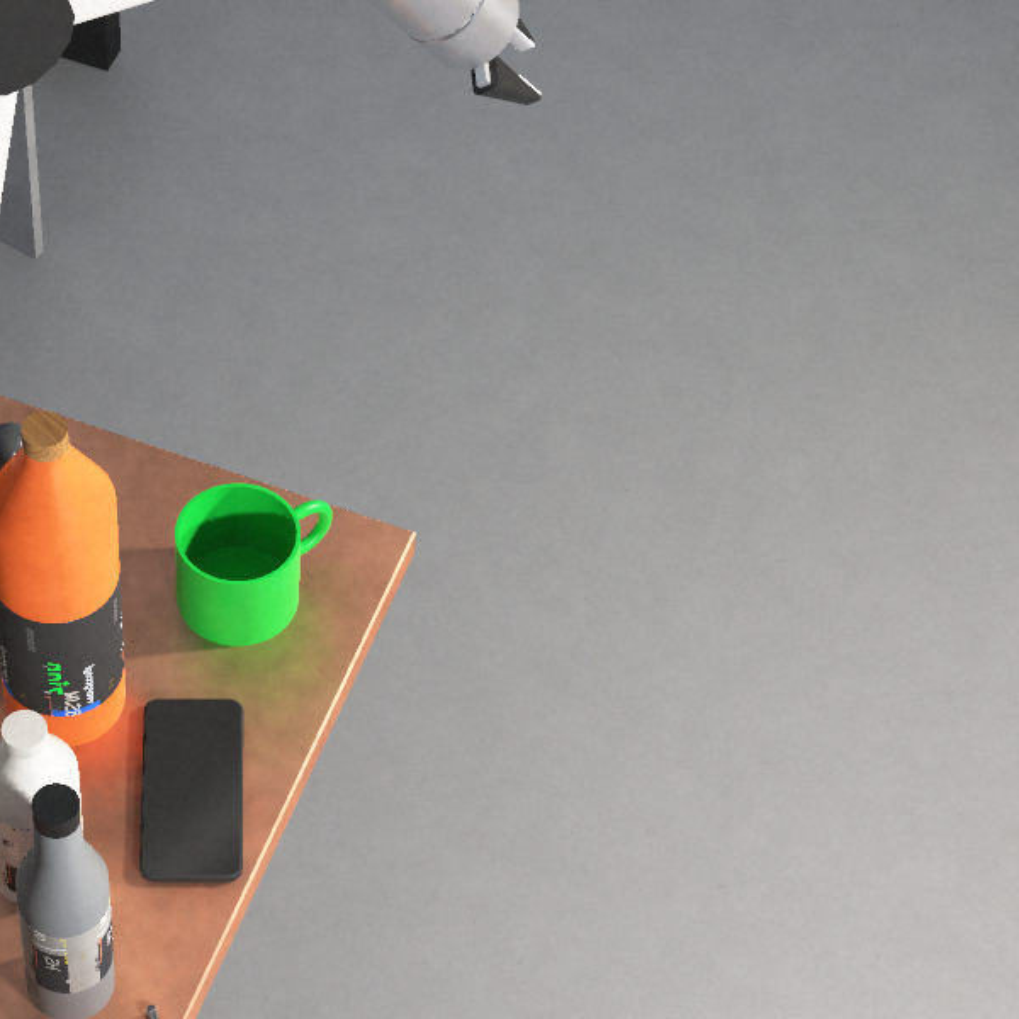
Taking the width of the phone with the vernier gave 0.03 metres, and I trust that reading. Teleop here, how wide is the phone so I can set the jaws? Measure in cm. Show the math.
True span = 3.0 cm (from the question)
Answer: 3.0 cm
